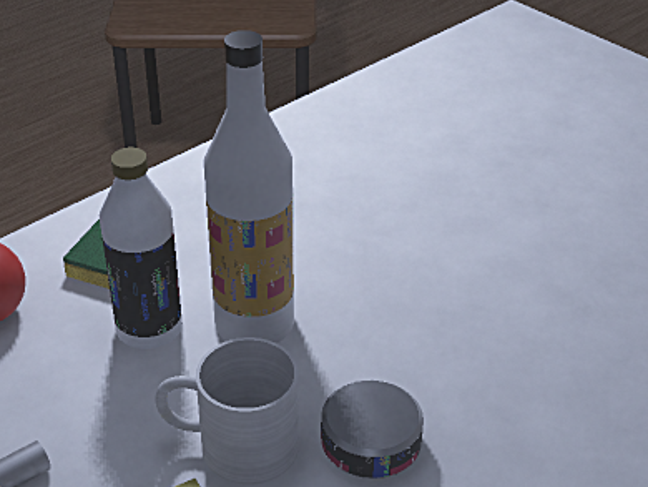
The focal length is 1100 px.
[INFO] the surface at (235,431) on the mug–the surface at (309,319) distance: 9 inches
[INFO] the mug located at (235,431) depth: 34 inches
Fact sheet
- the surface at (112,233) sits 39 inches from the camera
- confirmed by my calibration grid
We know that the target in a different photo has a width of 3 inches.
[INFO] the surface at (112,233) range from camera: 39 inches
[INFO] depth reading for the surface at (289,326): 43 inches
